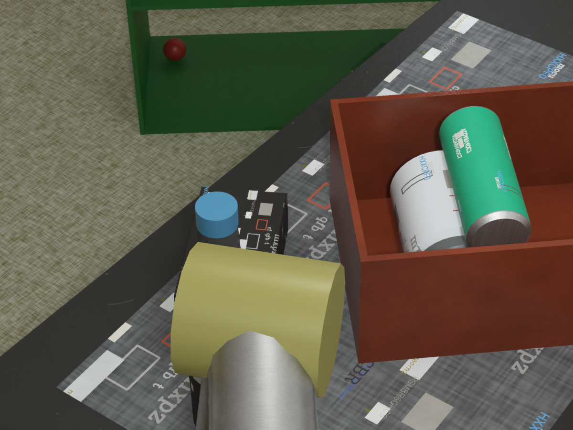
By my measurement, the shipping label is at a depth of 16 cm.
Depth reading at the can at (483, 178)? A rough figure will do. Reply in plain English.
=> Maybe 121 cm.
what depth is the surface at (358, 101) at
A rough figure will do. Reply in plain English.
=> Approximately 131 cm.
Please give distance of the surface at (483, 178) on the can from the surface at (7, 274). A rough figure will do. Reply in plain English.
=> Just about 136 cm.
